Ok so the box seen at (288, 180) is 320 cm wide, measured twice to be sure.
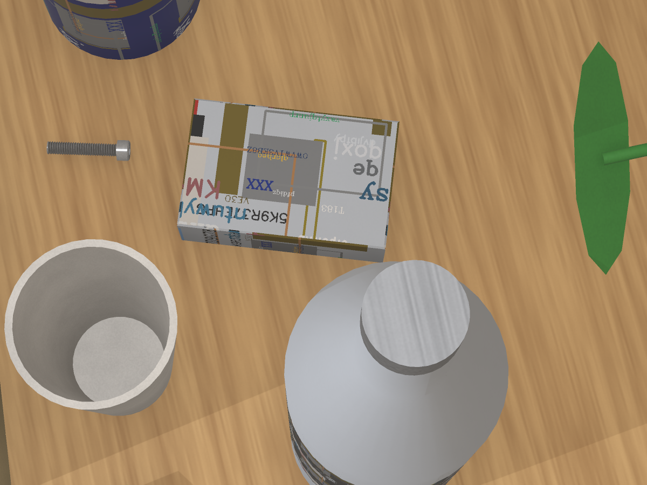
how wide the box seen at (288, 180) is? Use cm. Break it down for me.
320 cm can't be right, so I'll go by the picture.
Distance from the camera ≈ 79.3 cm
Edge pixels: (279, 250), (295, 109)
Apparent size = √((295 - 279)² + (250 - 109)²) = 142 px
Focal length ≈ 1800 px
Physical size = distance from the camera × apparent size / focal length = 79.3 × 142 / 1800 = 6.3 cm
